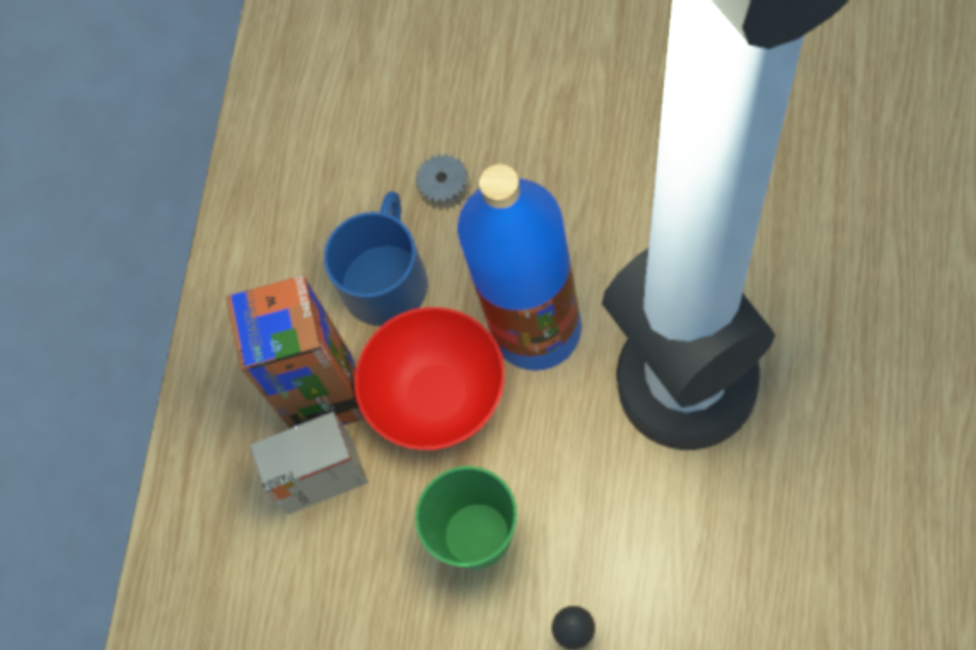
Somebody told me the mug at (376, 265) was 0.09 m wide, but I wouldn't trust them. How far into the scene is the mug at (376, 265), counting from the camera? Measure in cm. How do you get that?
Actual size ≈ 8.9 cm
Edges: (334, 283), (415, 244)
Size in the image = sqrt((415 - 334)^2 + (283 - 244)^2) = 90 px
Focal length ≈ 1500 px
Distance from the camera = focal length * actual size / size in the image = 1500 * 8.9 / 90 = 148.3 cm
